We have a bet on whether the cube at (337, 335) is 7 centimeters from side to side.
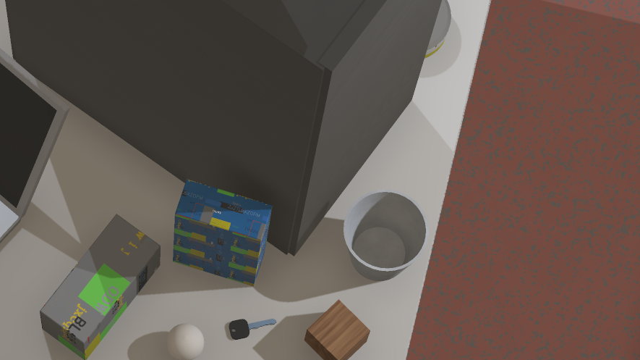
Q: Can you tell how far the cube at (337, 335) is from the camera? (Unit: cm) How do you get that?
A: Physical size ~ 5.5 cm
Opposite edges: (318, 354), (355, 316)
Size in the image = sqrt((355 - 318)**2 + (354 - 316)**2) = 53 px
Focal length ~ 2590 px
Distance from the camera = focal length * physical size / size in the image = 2590 * 5.5 / 53 = 268.8 cm
